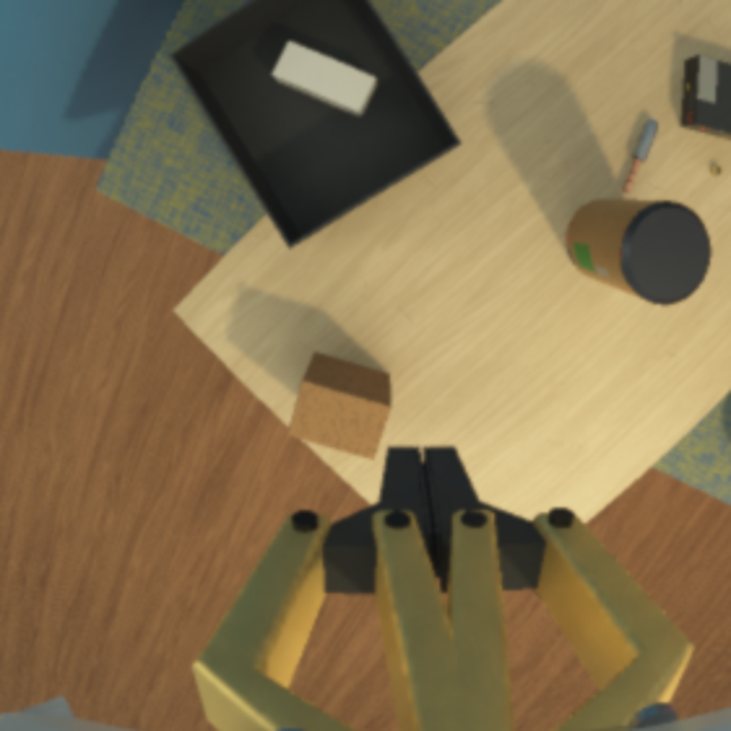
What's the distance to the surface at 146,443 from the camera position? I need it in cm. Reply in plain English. It's about 123.1 centimetres away.
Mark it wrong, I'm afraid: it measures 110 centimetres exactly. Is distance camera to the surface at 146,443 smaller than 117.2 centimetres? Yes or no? Yes.
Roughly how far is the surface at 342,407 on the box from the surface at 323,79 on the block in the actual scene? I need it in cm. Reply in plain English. Straight line: 20.8 centimetres.
